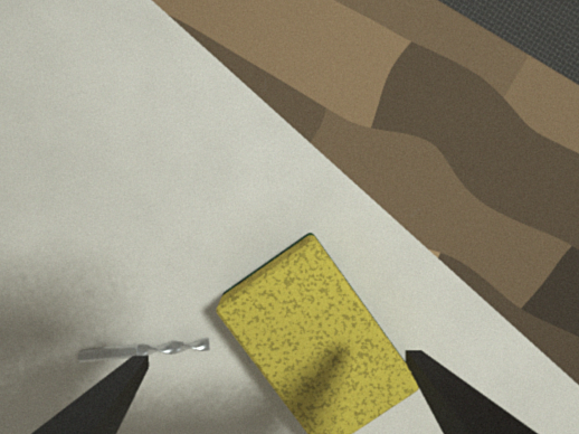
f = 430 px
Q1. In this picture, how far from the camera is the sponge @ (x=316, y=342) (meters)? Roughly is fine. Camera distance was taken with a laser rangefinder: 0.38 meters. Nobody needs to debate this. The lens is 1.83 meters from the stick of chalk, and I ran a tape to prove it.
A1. 0.38 meters

